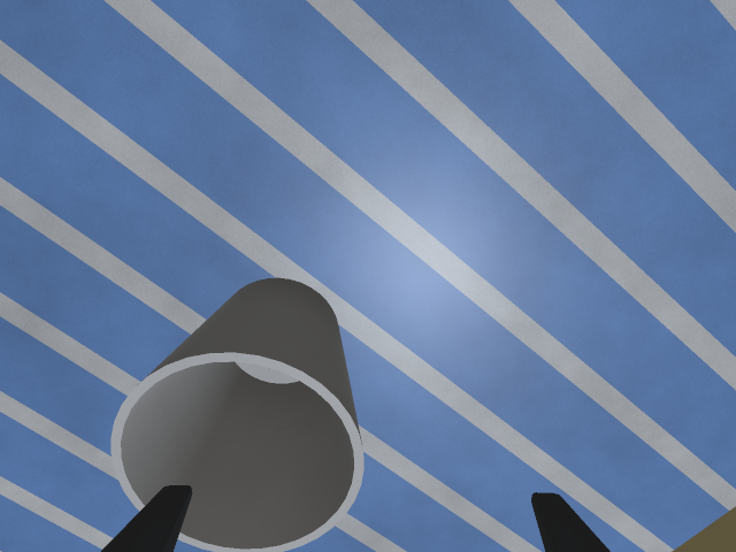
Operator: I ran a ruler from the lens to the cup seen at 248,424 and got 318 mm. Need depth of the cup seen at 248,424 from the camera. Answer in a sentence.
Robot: Along the camera's viewing axis, the cup seen at 248,424 is 318 mm out.
